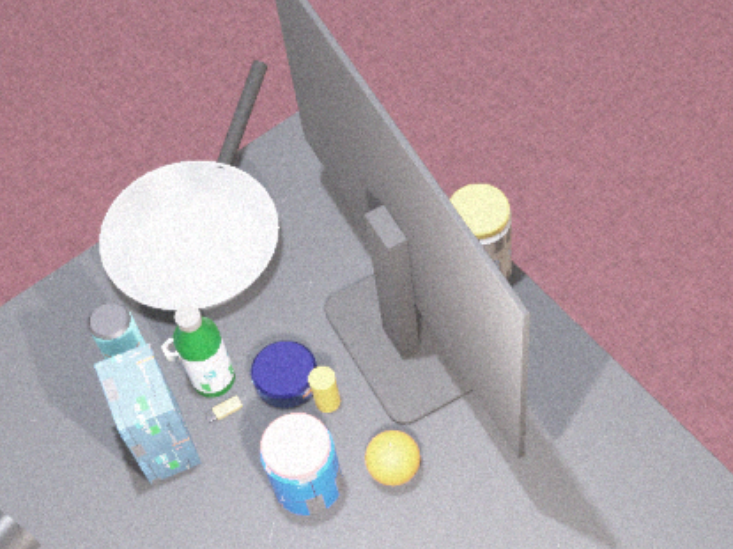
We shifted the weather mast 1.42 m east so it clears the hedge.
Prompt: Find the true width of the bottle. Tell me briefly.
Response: 0.05 m or so.

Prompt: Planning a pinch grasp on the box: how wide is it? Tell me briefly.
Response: About 0.07 m.

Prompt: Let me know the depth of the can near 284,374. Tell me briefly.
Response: 1.69 m, roughly.

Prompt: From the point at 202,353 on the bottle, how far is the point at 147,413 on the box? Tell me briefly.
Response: 0.12 m

